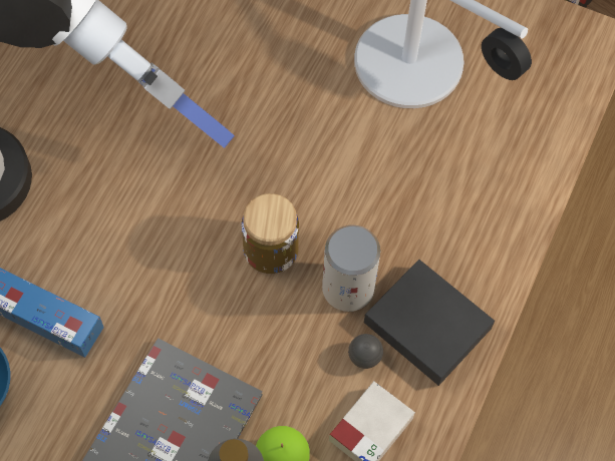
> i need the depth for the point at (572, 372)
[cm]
The point at (572, 372) sits 213 centimeters from the camera.
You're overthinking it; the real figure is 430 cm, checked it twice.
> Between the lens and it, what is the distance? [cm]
The z-distance from the camera to the point at (572, 372) is 430 centimeters.
